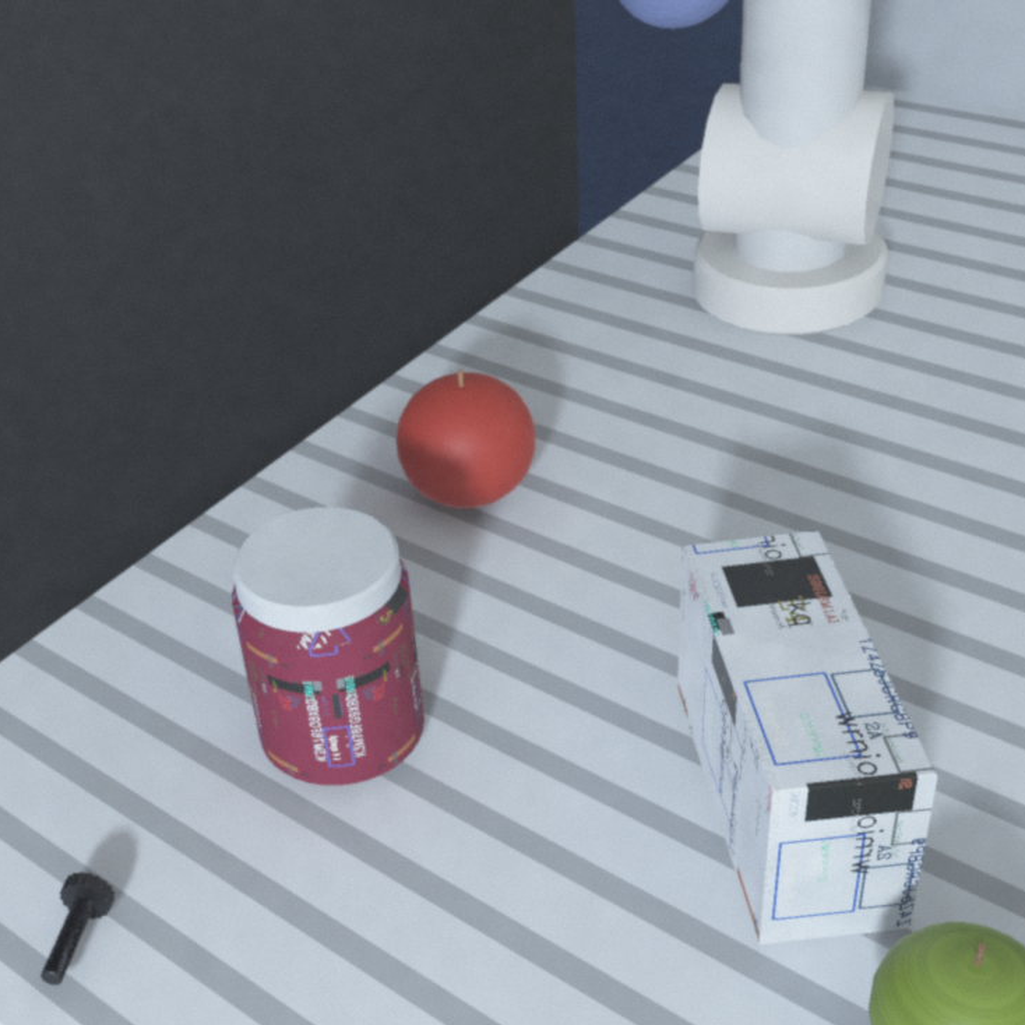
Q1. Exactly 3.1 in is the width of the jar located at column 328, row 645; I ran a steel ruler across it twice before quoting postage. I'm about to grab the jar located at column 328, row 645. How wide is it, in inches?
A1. 3.1 in

